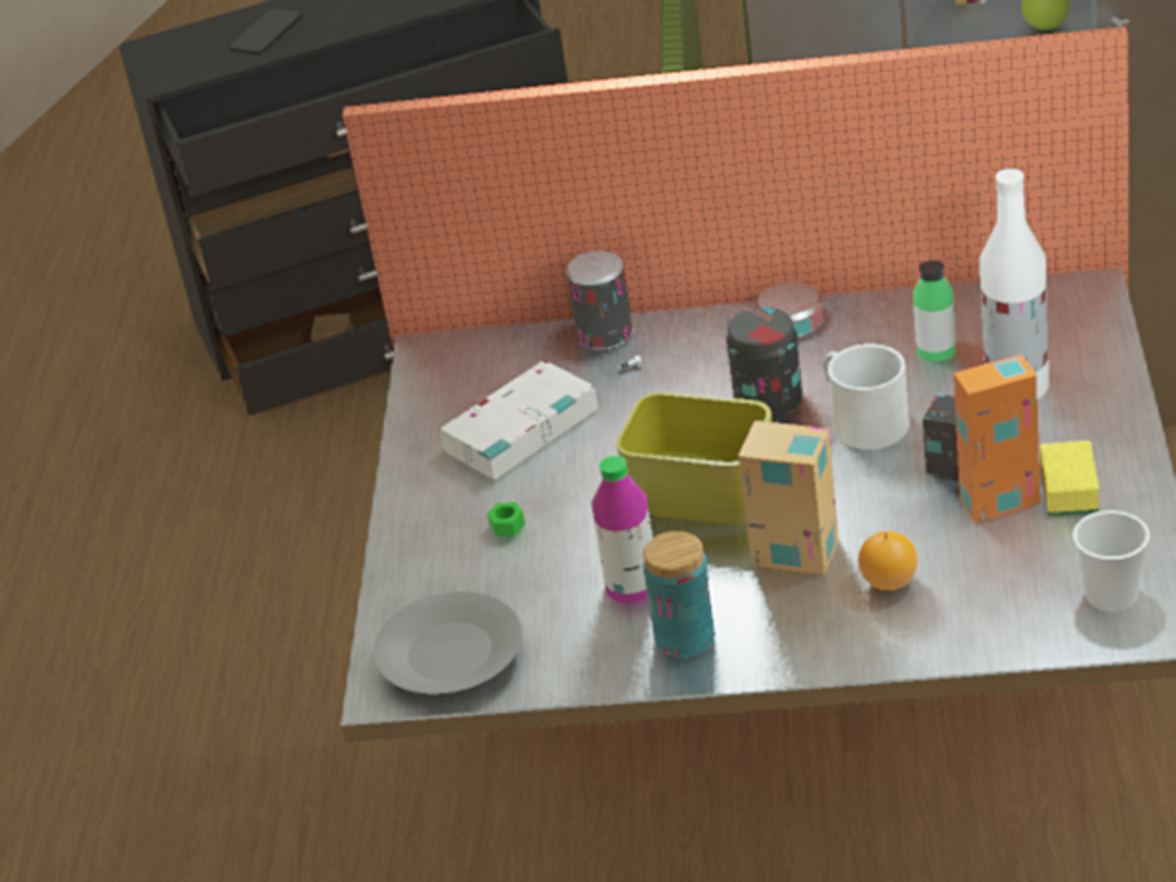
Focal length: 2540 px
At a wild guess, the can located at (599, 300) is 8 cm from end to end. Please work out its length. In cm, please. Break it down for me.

Depth ≈ 327.4 cm
Endpoints: (592, 251), (607, 347)
Apparent size = √((607 − 592)² + (347 − 251)²) = 97 px
Real size = depth × apparent size ÷ focal length = 327.4 × 97 ÷ 2540 = 12.5 cm
